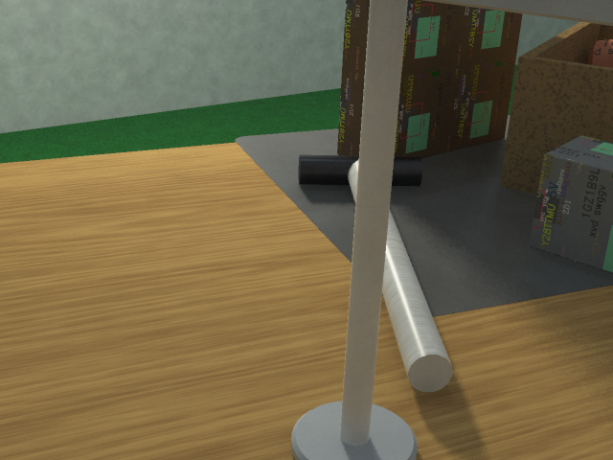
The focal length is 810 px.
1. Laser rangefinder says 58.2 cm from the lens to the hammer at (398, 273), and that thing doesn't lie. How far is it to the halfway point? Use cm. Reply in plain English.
Going by the figure you gave, it's 29.1 centimeters.
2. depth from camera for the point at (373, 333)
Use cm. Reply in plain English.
40.9 centimeters.
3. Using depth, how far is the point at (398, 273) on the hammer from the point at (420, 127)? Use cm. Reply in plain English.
It comes to 33.9 centimeters.
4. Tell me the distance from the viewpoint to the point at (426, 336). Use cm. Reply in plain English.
It's 50.5 centimeters away.
